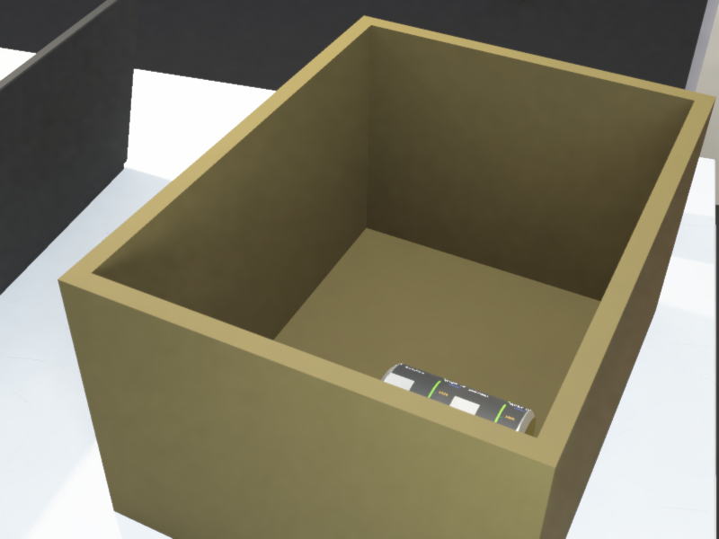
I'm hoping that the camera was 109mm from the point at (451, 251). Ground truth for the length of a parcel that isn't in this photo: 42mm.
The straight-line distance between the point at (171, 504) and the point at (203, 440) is 92mm.
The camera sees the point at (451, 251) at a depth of 928mm.
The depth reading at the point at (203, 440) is 588mm.
